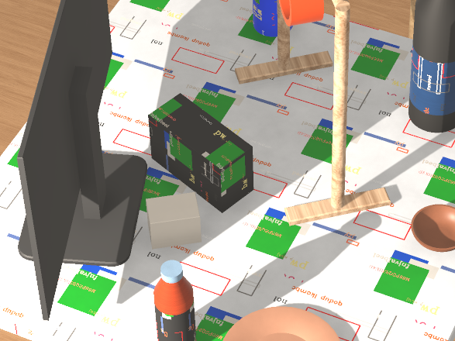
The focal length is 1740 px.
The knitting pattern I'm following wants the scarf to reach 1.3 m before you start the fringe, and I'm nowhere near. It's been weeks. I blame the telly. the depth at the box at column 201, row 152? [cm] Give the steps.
Actual span: about 19.4 cm
Endpoints: (151, 113), (251, 190)
Span in pixels = sqrt((251 - 151)^2 + (190 - 113)^2) = 126 px
Distance = focal length * actual span / span in pixels = 1740 * 19.4 / 126 = 267.9 cm
